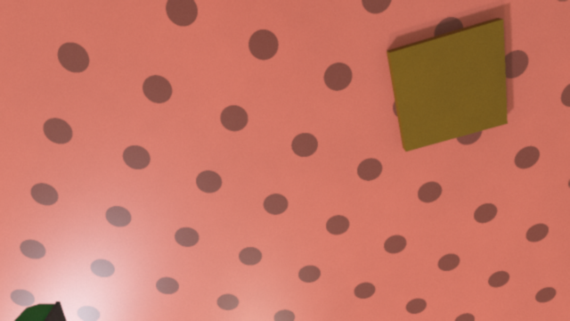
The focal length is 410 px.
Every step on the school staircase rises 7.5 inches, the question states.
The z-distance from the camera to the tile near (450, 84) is 7 inches.
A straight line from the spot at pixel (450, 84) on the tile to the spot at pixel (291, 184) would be 3.4 inches long.
